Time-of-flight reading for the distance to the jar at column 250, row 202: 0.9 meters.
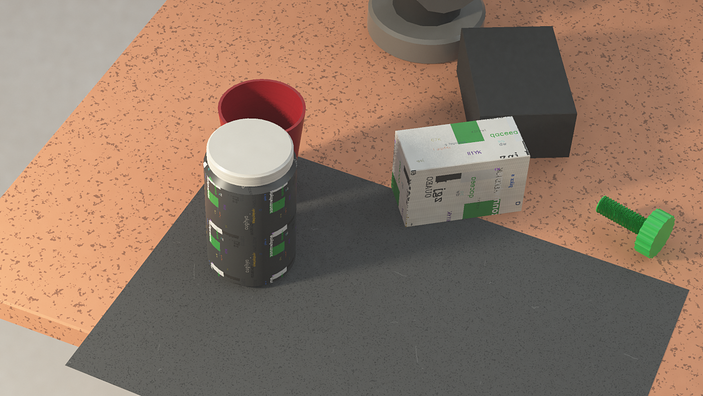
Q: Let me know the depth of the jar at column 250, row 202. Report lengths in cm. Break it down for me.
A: Distance from the camera = 90.0 cm (given)
So the depth is 90.0 cm.
